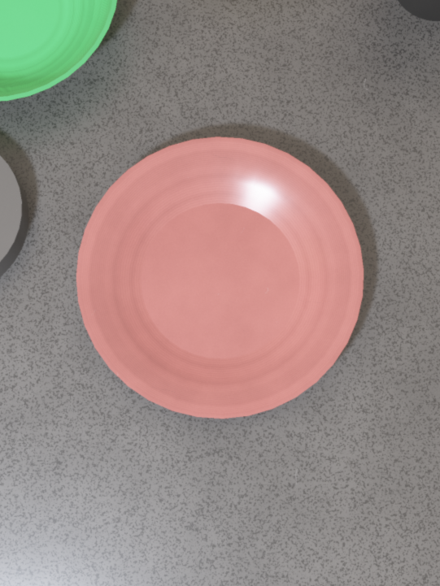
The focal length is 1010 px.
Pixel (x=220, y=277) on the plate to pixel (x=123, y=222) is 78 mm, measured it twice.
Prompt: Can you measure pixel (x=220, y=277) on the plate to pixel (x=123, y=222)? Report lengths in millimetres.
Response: 78 mm.

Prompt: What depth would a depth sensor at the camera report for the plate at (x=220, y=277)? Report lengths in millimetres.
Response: 710 mm.

